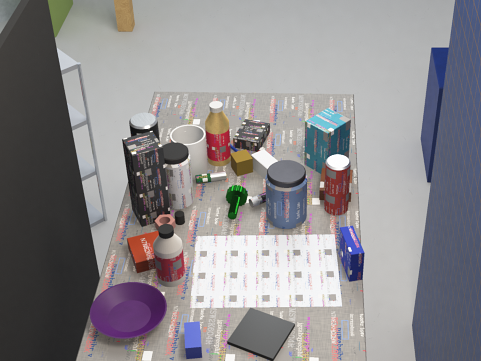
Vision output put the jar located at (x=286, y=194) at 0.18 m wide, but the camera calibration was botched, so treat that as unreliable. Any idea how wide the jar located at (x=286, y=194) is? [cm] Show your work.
Depth ≈ 180.5 cm
Edge pixels: (266, 194), (306, 194)
Size in pixels = 306 - 266 = 40 px
Focal length ≈ 850 px
Real size = depth · size in pixels / focal length = 180.5 · 40 / 850 = 8.5 cm
